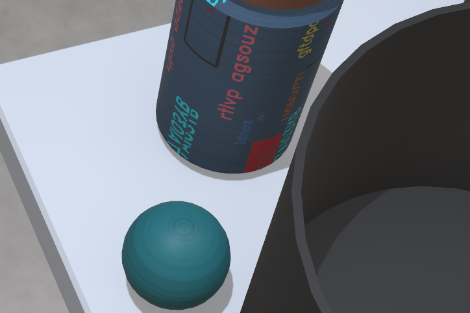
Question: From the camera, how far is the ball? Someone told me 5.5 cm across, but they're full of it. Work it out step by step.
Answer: Actual size ≈ 4.2 cm
Endpoints: (137, 293), (214, 216)
Apparent size = √((214 − 137)² + (293 − 216)²) = 109 px
Focal length ≈ 1030 px
Depth = focal length × actual size / apparent size = 1030 × 4.2 / 109 = 39.7 cm
